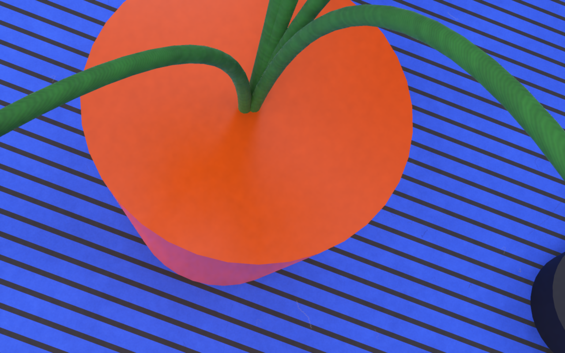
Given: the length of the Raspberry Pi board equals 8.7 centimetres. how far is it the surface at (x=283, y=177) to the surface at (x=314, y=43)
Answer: around 4.6 centimetres
